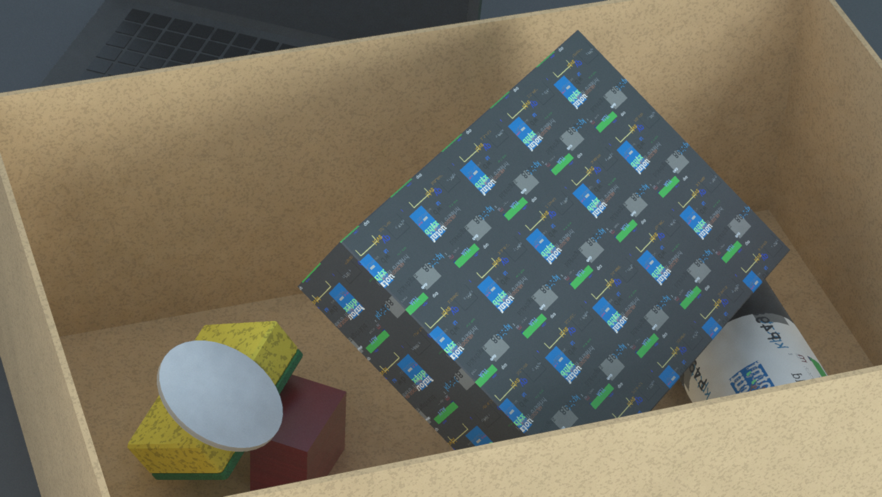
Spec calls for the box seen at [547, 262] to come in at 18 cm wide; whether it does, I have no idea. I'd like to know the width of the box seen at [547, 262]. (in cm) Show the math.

Distance from the camera ~ 157.0 cm
Endpoints: (436, 156), (664, 394)
Size in pixels = sqrt((664 - 436)**2 + (394 - 156)**2) = 330 px
Focal length ~ 2530 px
True size = distance from the camera * size in pixels / focal length = 157.0 * 330 / 2530 = 20.5 cm
